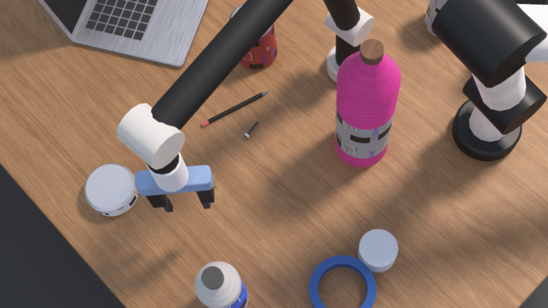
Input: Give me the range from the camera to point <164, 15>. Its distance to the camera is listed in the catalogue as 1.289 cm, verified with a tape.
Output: Roughly 1.289 metres. The 1.289 cm figure must have the wrong number or unit.
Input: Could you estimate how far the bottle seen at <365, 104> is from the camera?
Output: 0.947 metres
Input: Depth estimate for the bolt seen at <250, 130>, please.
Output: 1.194 metres
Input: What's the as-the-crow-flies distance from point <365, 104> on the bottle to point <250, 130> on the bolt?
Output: 0.298 metres
